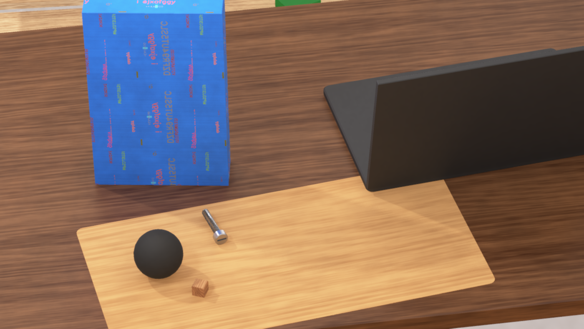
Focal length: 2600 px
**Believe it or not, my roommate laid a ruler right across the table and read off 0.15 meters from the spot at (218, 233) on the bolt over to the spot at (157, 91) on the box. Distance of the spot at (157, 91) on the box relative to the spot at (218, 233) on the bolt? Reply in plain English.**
Straight-line distance, the spot at (218, 233) on the bolt to the spot at (157, 91) on the box: 0.15 meters.

